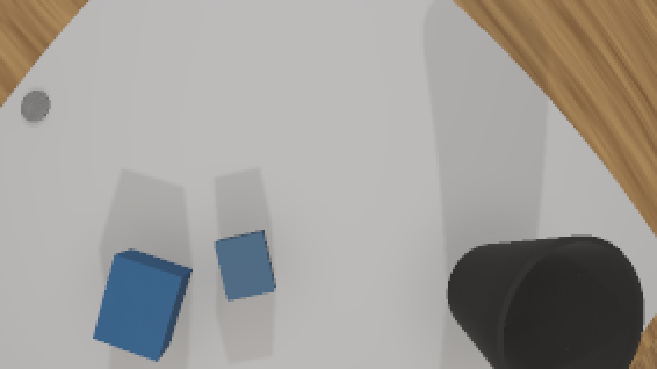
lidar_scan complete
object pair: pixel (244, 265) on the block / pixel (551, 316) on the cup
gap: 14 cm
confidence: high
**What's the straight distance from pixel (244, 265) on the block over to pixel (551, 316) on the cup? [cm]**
14 centimeters

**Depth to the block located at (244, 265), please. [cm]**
20.6 centimeters

